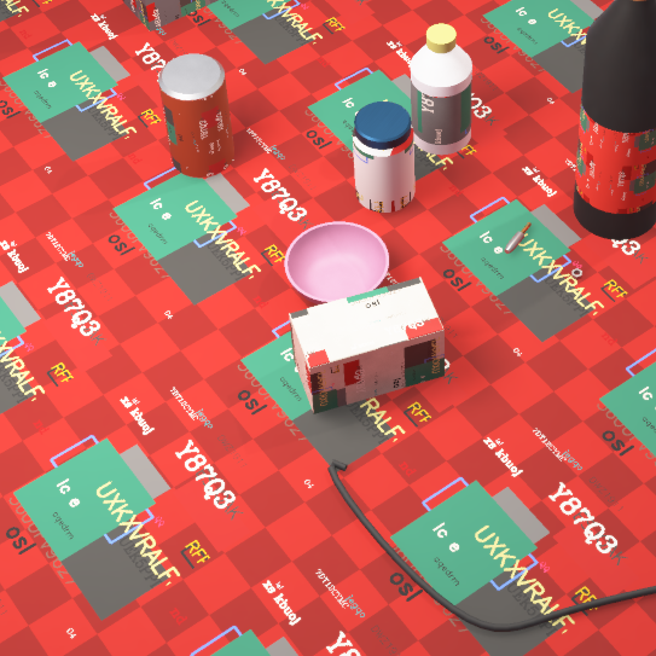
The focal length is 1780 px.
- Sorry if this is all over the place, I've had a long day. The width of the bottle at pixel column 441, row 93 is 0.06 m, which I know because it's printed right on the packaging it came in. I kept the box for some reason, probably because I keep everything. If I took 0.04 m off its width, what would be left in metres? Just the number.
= 0.02
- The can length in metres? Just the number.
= 0.13
